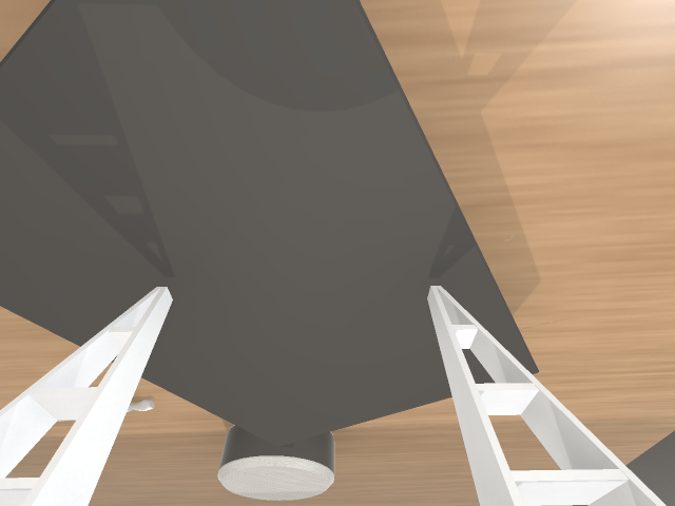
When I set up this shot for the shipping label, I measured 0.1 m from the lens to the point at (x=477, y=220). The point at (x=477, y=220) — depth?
0.1 m

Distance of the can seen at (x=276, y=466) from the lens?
about 0.16 m

